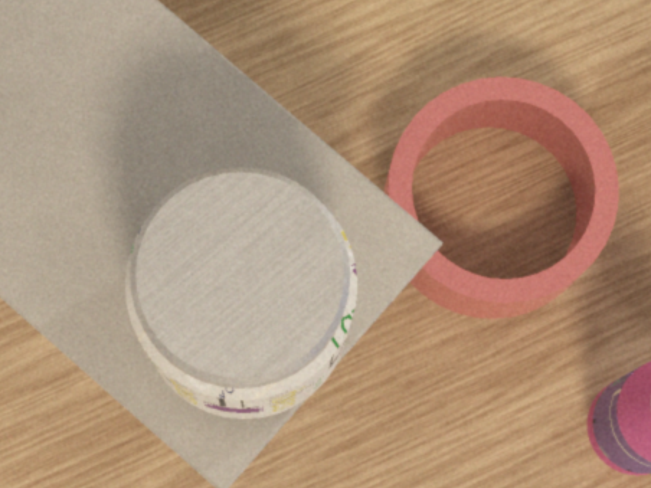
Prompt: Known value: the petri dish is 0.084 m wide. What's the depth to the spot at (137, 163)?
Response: 0.648 m

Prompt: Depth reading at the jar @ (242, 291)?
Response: 0.544 m

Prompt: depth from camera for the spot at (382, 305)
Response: 0.641 m

